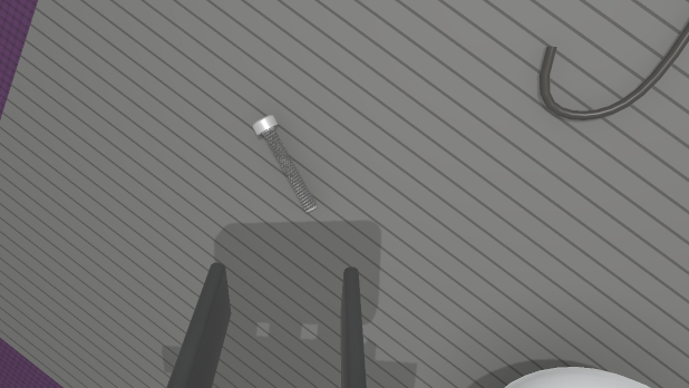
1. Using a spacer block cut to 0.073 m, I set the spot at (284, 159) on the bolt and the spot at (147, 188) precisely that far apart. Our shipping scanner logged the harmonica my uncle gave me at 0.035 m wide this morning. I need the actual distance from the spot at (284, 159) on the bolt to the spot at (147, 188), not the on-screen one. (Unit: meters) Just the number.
0.073
